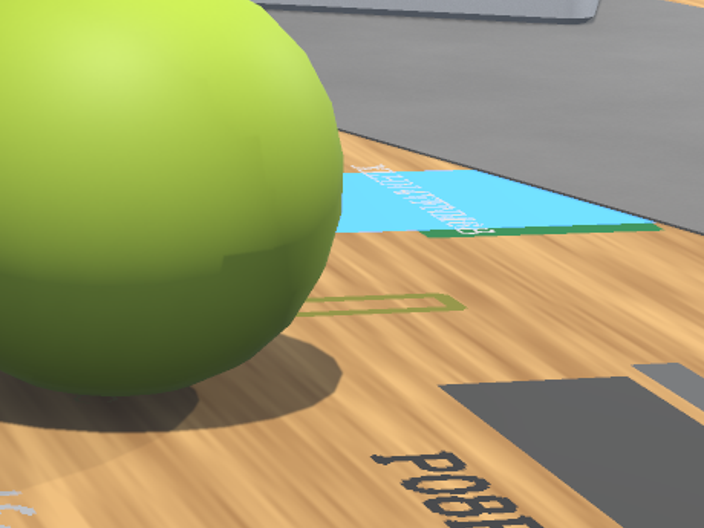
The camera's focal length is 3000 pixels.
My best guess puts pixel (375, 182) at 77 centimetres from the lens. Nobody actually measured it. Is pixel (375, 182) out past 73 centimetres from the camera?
nope

